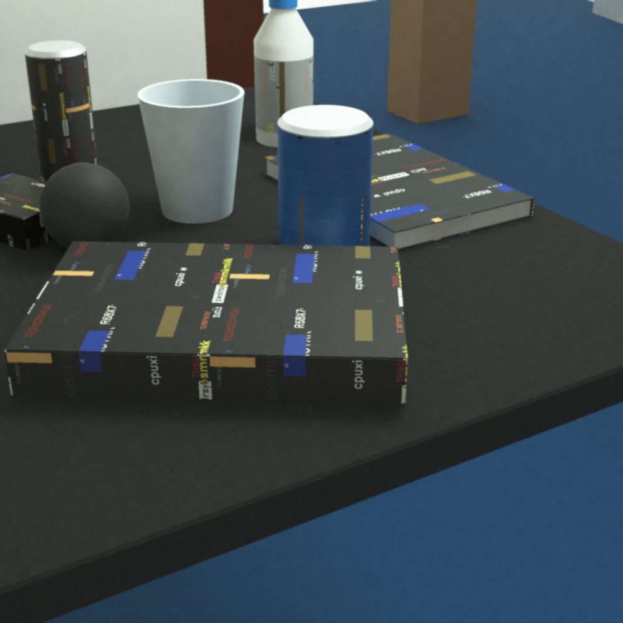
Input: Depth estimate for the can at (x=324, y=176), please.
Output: 764 millimeters
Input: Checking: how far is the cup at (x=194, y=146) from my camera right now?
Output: 836 millimeters
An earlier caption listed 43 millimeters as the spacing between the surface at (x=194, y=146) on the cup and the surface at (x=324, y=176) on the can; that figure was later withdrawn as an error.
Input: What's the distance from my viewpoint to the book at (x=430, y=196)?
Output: 887 millimeters
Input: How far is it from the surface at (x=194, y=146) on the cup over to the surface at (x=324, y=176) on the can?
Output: 134 millimeters
